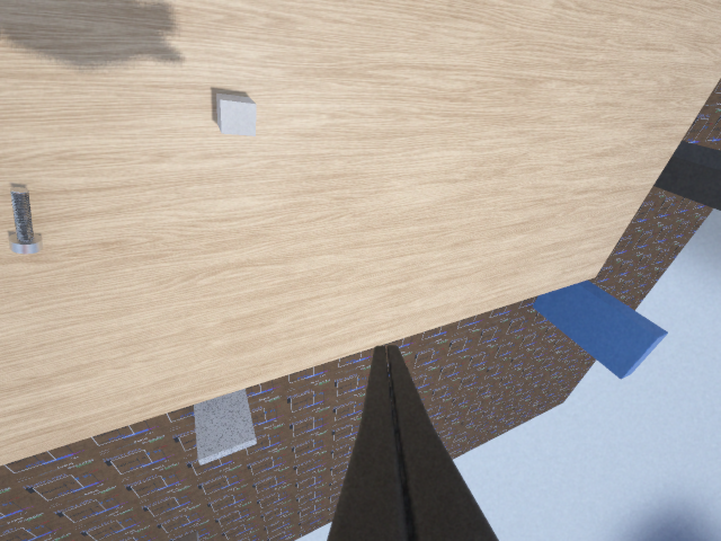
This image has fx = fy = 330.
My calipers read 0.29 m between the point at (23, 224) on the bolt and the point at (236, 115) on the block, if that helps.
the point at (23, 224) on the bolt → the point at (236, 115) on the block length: 0.29 m.
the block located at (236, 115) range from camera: 0.416 m.
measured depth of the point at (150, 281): 0.536 m.
